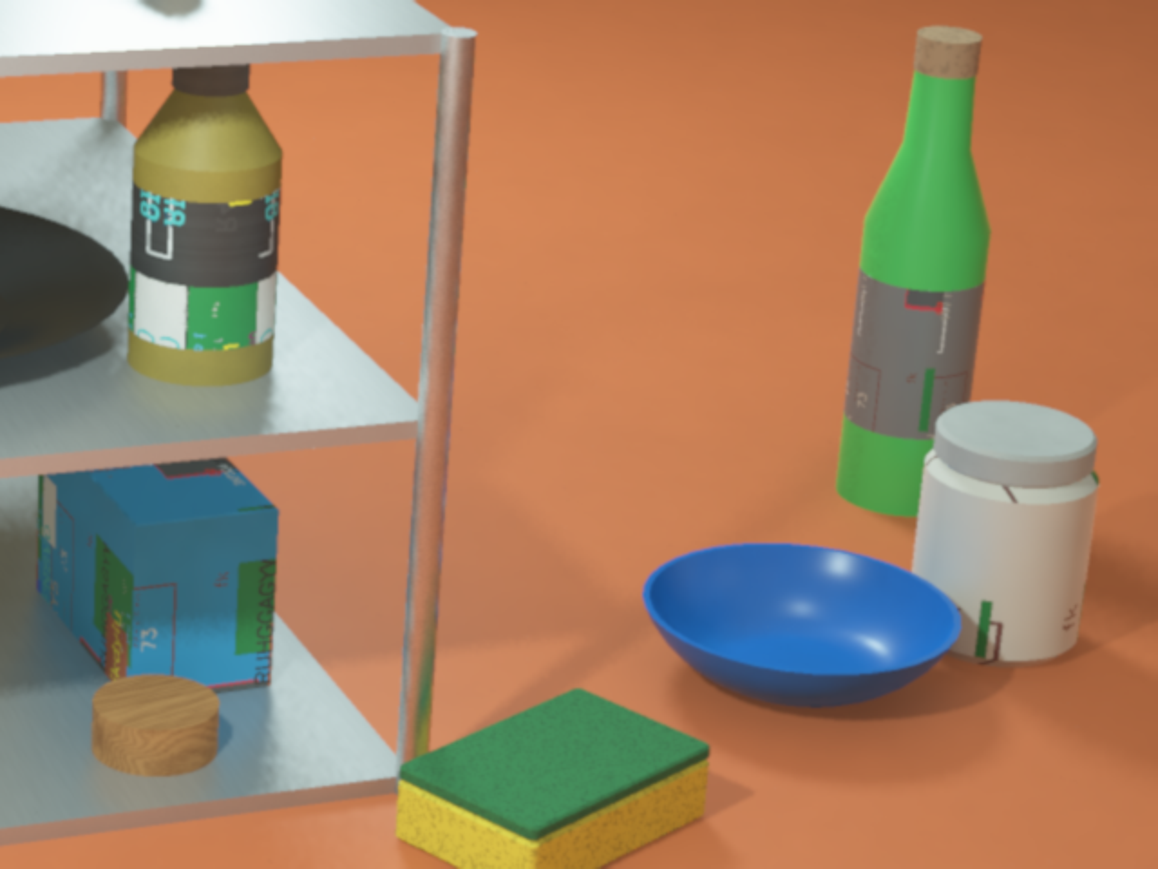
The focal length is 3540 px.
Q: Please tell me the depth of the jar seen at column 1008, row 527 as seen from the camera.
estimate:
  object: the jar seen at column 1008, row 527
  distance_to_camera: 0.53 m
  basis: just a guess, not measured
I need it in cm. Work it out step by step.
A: Actual span ≈ 11.7 cm
Edge pixels: (987, 665), (1020, 403)
Span in the image = sqrt((1020 - 987)^2 + (665 - 403)^2) = 264 px
Depth = focal length * actual span / span in the image = 3540 * 11.7 / 264 = 156.9 cm
